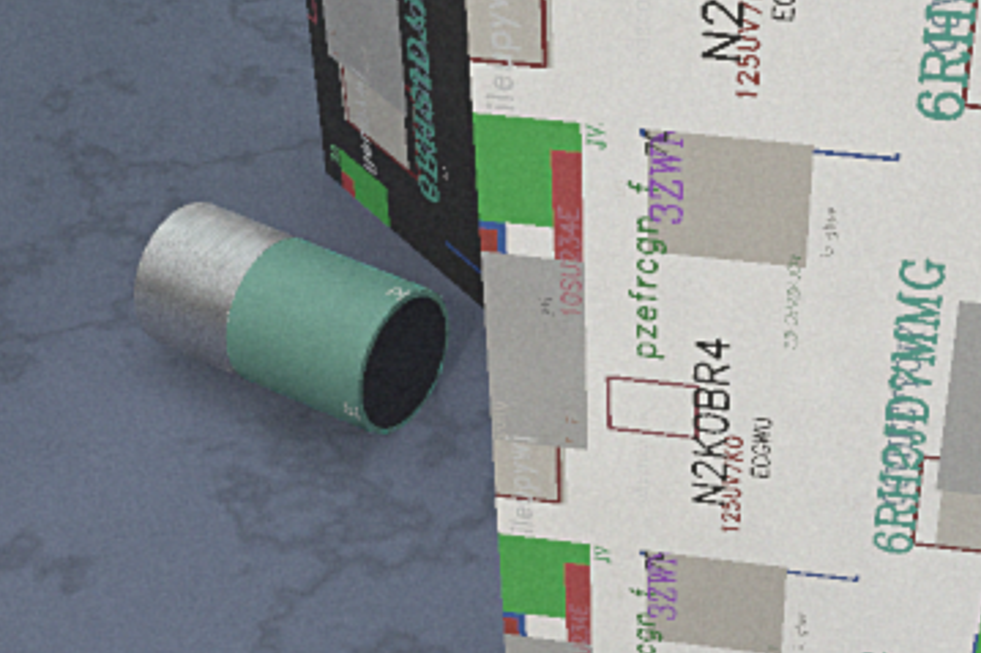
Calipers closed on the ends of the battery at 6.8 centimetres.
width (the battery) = 3.2 centimetres
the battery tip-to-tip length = 6.8 centimetres
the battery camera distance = 45 centimetres
